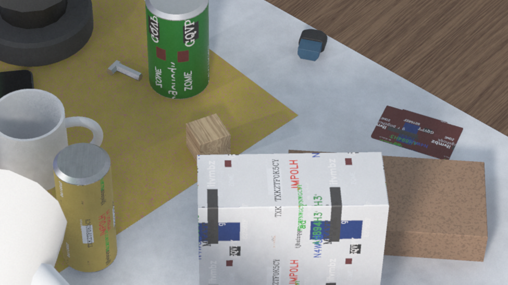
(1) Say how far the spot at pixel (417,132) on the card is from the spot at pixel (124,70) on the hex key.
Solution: Straight line: 0.3 meters.
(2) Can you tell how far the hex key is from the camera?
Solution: Maybe 1.7 meters.
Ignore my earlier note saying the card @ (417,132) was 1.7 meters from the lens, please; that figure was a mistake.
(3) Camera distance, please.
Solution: Close to 1.6 meters.
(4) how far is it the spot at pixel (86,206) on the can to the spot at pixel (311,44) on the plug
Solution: Roughly 0.4 meters in a straight line.
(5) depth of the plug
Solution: Around 1.7 meters.
